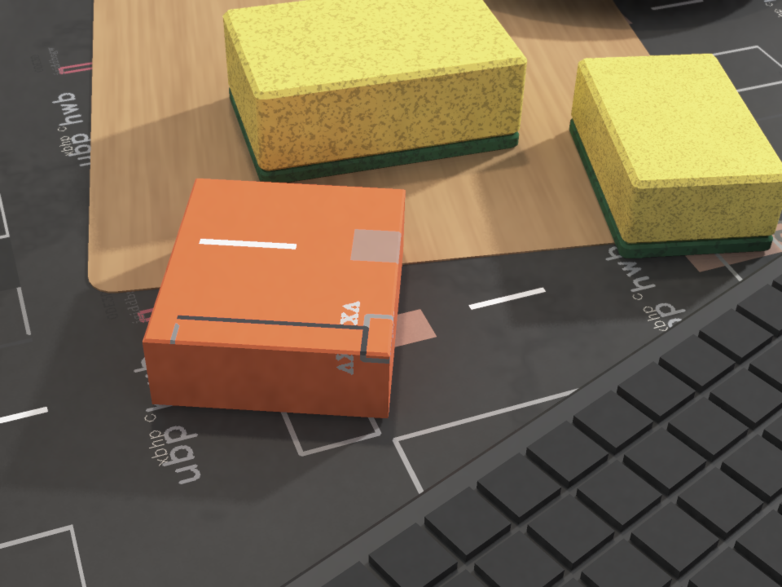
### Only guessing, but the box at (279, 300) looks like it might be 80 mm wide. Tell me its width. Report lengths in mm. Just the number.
72

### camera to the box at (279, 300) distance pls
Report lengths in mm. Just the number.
357

